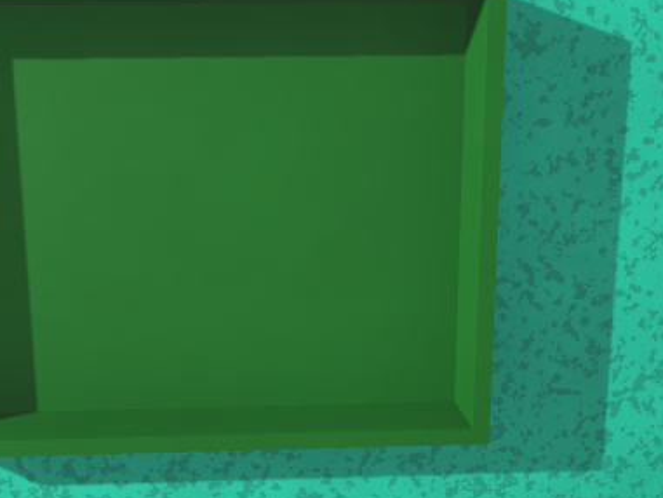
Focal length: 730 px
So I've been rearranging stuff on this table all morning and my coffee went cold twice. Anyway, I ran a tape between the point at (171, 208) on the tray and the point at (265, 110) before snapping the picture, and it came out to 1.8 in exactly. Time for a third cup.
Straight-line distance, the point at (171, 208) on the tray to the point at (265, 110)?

1.8 in

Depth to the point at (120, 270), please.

around 9.7 in

